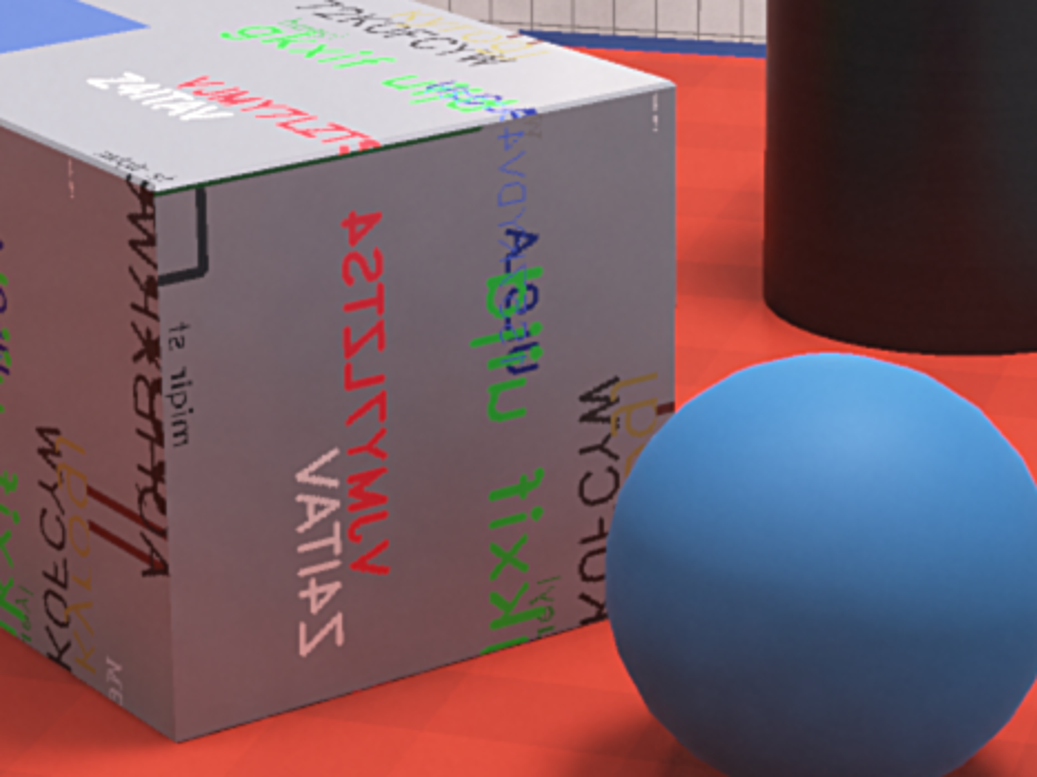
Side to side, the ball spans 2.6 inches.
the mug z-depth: 29.1 inches
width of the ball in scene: 2.6 inches
